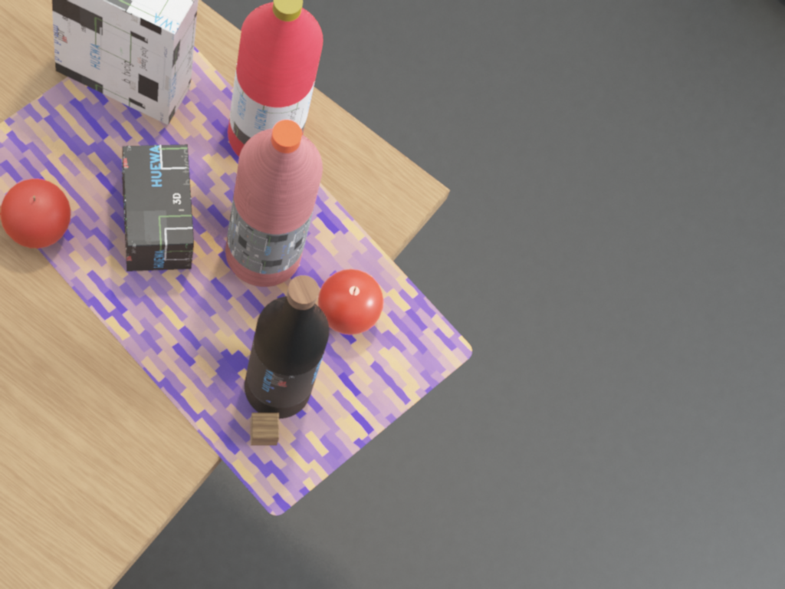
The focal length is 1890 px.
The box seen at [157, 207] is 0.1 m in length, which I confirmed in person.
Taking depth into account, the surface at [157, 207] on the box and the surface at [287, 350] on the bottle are 0.2 m apart.
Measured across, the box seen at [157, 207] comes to 0.05 m.
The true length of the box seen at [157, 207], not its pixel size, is 0.1 m.
